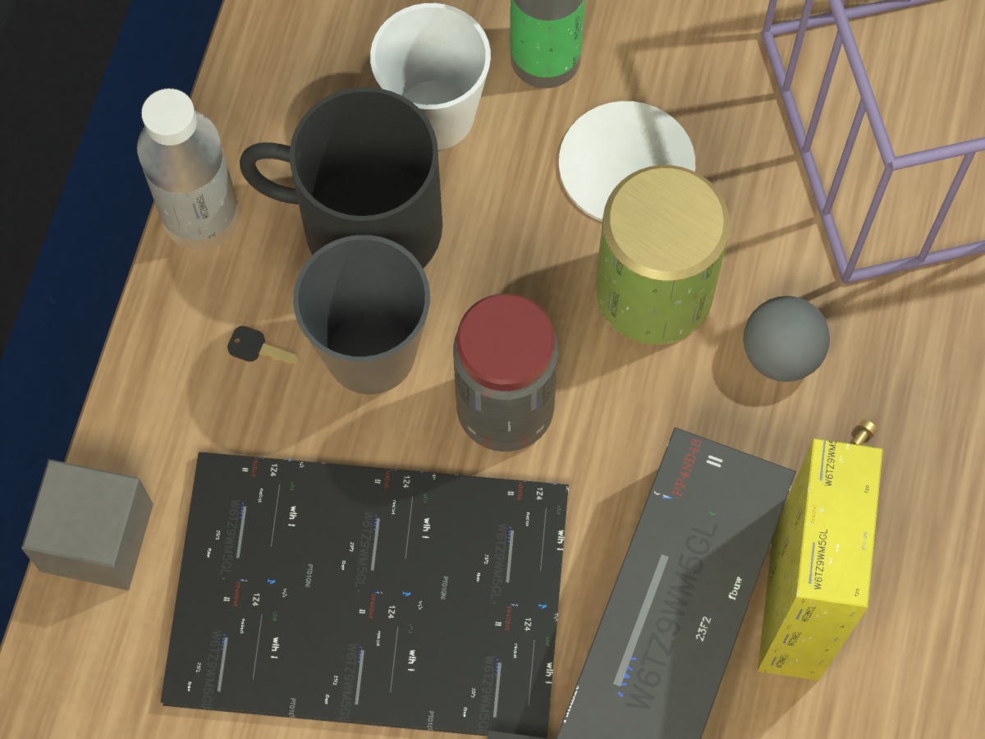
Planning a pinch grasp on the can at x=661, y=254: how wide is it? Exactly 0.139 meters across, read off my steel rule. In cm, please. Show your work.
Real size ≈ 13.9 cm, as given
Answer: 13.9 cm
